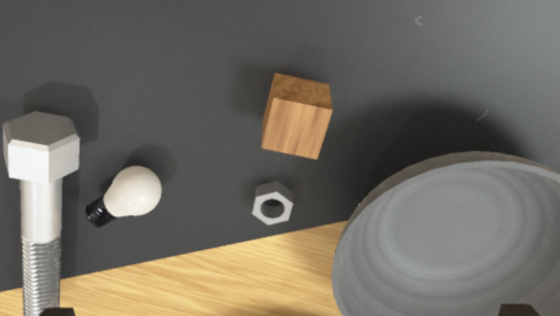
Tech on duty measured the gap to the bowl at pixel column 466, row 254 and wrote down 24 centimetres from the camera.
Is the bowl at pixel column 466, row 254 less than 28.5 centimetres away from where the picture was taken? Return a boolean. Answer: True
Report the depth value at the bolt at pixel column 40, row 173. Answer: 19.5 centimetres from the camera.
